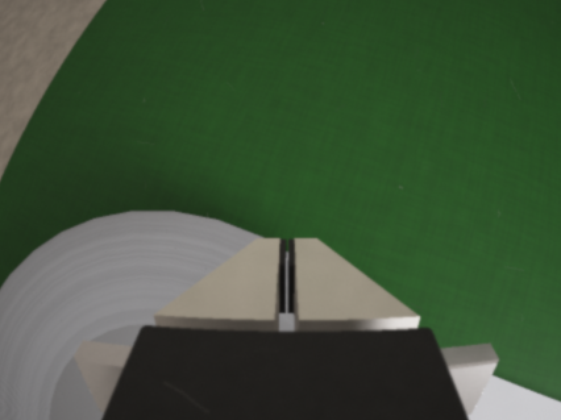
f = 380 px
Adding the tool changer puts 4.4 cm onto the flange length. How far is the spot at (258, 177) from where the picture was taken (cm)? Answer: Approximately 20.4 cm.
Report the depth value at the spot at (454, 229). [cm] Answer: Approximately 18.5 cm.
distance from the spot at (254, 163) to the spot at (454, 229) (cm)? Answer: Approximately 11.3 cm.
